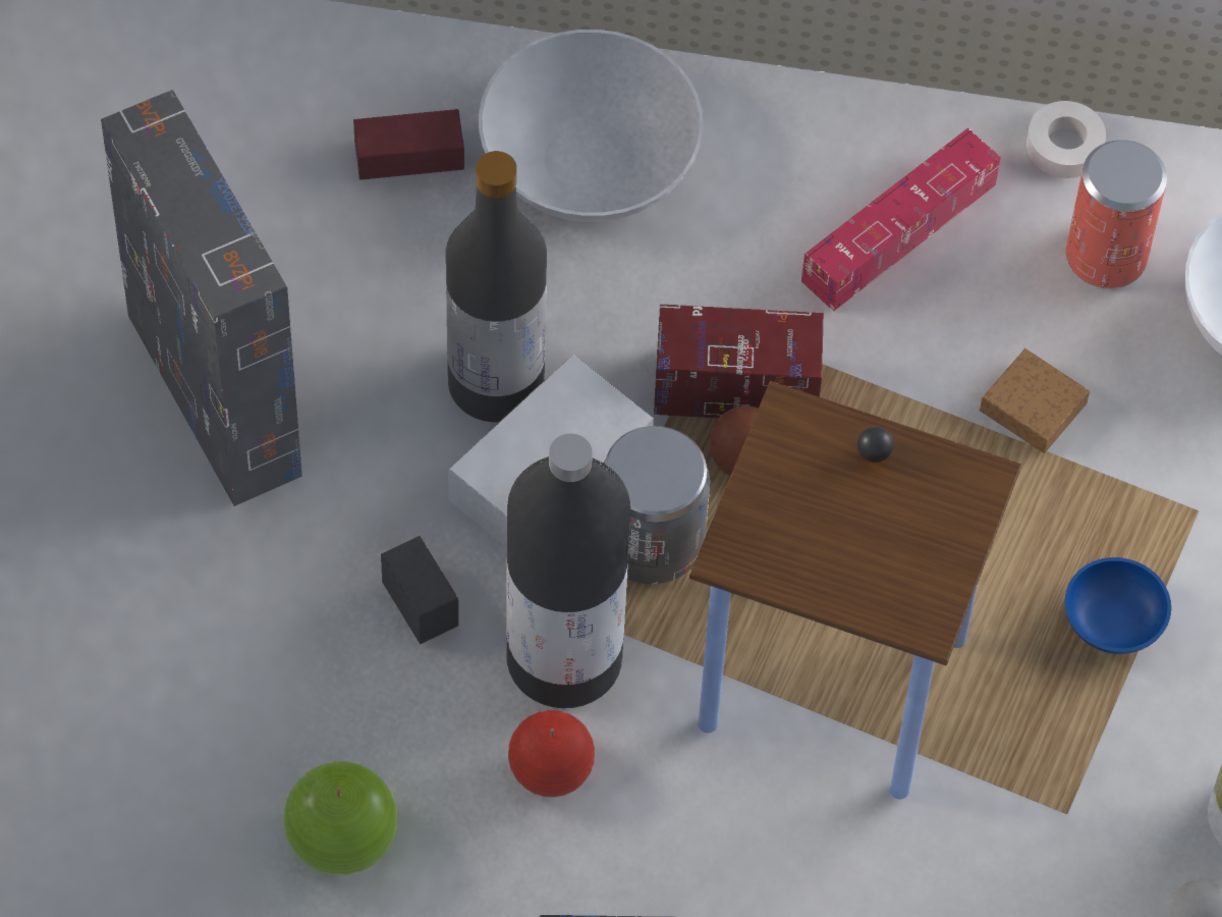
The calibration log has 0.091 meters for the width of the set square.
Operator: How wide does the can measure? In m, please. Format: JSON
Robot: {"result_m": 0.06}
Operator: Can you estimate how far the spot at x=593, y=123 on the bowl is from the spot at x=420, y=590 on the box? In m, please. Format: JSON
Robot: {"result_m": 0.47}
